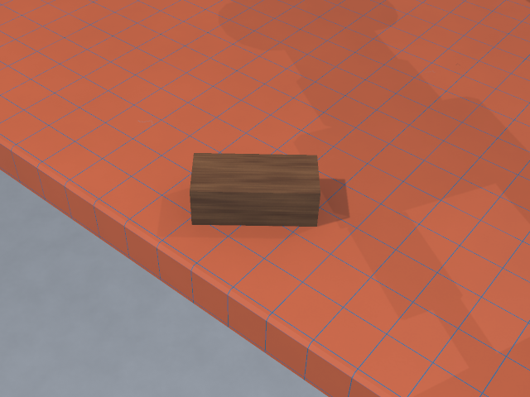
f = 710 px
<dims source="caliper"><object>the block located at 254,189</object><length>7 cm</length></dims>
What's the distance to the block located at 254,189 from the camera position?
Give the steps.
Actual size ≈ 7.0 cm, as given
Endpoints: (190, 188), (320, 191)
Apparent size = √((320 - 190)² + (191 - 188)²) = 130 px
Distance from the camera = focal length × actual size / apparent size = 710 × 7.0 / 130 = 38.2 cm
